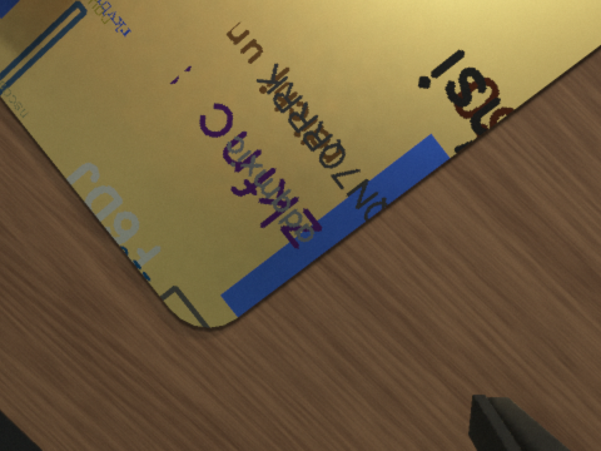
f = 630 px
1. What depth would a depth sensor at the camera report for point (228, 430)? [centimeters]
19
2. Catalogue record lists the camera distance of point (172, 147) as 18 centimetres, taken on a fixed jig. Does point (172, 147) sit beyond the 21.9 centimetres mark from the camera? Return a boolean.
false
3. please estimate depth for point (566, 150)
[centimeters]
17.2
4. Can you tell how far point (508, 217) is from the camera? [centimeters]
17.6
